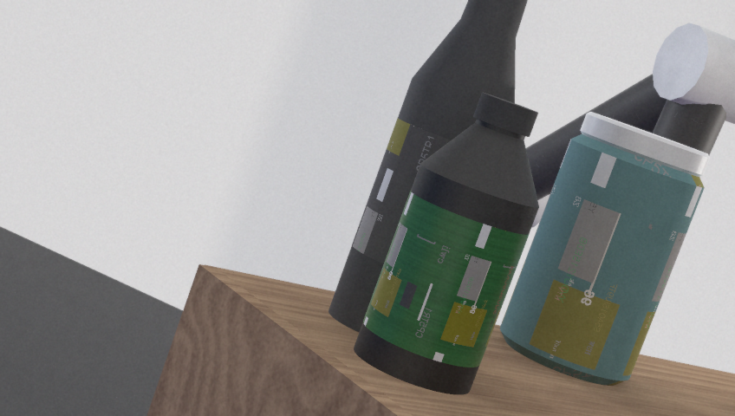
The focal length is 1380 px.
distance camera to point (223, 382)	72.9 cm
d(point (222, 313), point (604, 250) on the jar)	23.3 cm
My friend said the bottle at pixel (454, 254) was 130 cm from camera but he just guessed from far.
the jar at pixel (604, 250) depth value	81.8 cm
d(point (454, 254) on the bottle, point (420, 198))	3.3 cm
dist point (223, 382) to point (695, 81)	63.9 cm
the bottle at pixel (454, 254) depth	67 cm
